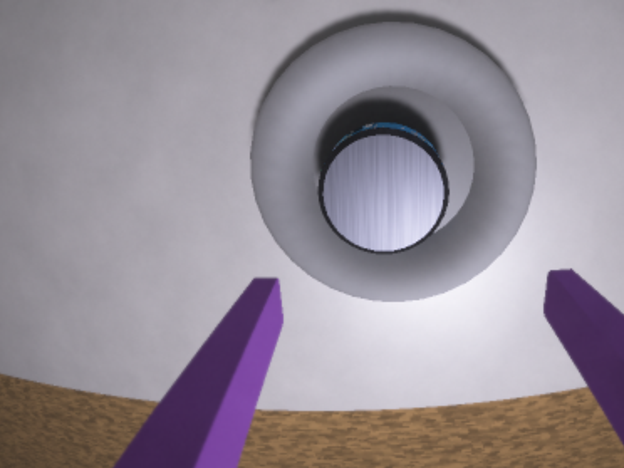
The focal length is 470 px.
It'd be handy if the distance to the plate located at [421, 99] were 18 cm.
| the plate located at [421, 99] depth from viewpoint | 30.2 cm |
